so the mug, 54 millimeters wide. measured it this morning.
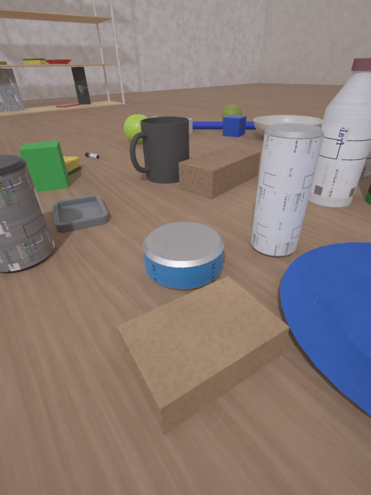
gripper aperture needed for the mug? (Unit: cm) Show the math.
True size = 5.4 cm (given)
Answer: 5.4 cm
